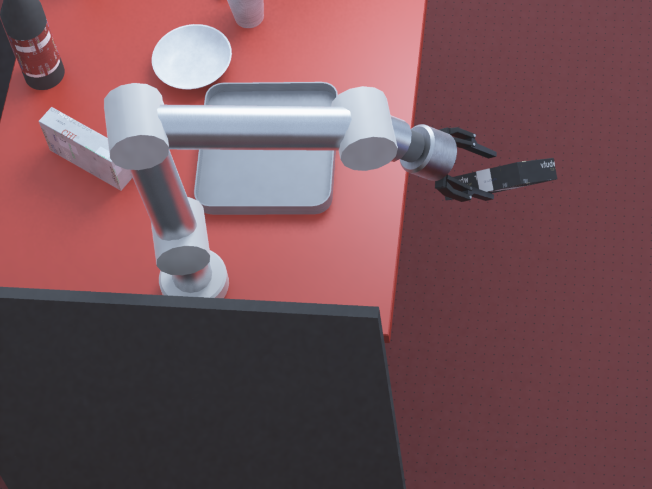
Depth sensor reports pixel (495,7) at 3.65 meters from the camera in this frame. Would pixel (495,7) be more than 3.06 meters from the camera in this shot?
yes
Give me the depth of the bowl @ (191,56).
2.74 meters.
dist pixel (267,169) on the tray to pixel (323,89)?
I get 0.15 meters.
